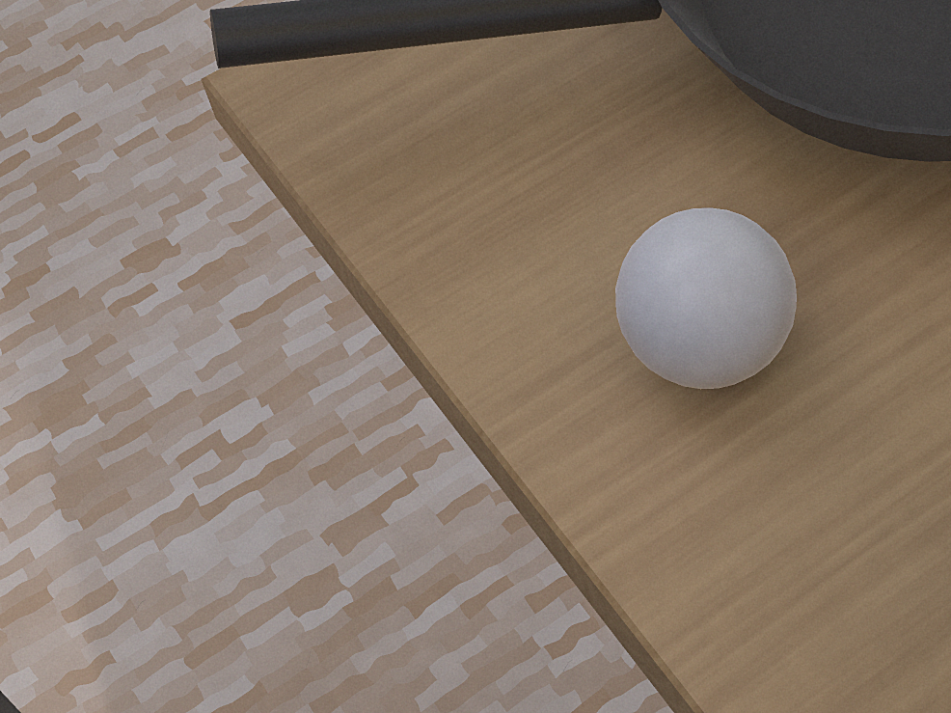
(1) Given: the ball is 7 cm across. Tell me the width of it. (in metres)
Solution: 0.07 m
